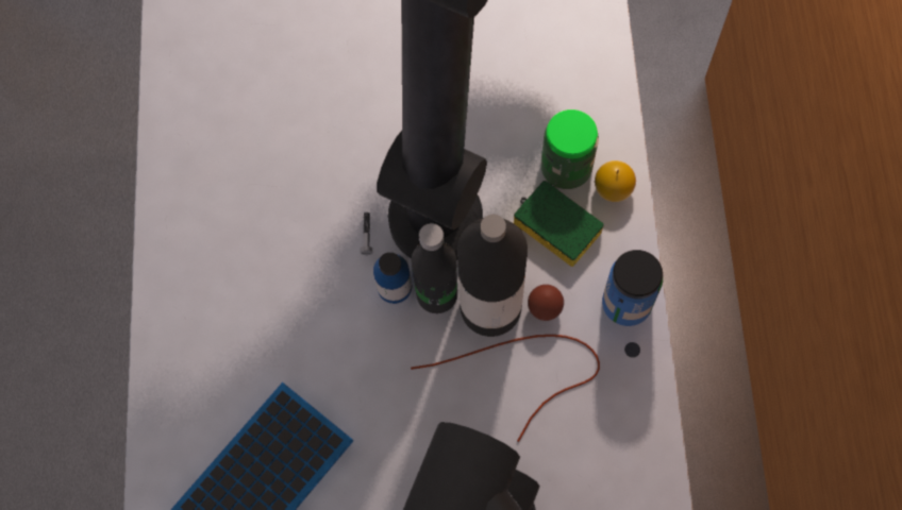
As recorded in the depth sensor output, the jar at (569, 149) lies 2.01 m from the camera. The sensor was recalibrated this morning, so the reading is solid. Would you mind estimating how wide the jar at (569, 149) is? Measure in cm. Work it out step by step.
Distance from the camera ≈ 201.0 cm (given)
Edges: (542, 146), (596, 152)
Size in the image = √((596 − 542)² + (152 − 146)²) = 54 px
Focal length ≈ 1210 px
Real size = distance from the camera × size in the image / focal length = 201.0 × 54 / 1210 = 9.0 cm
